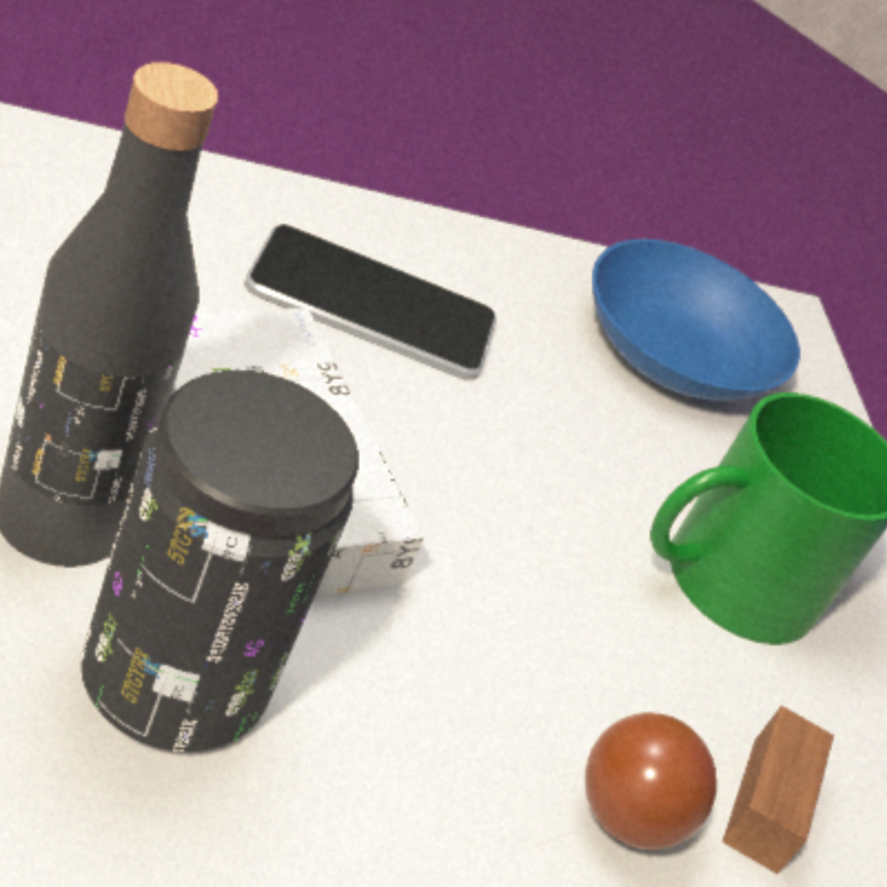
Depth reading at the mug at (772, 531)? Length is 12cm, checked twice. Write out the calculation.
Actual size = 12.0 cm (as stated)
Edges: (701, 613), (851, 413)
Size in pixels = sqrt((851 - 701)^2 + (613 - 413)^2) = 250 px
Focal length: about 1520 px
Distance from the camera = focal length * actual size / size in pixels = 1520 * 12.0 / 250 = 73.0 cm
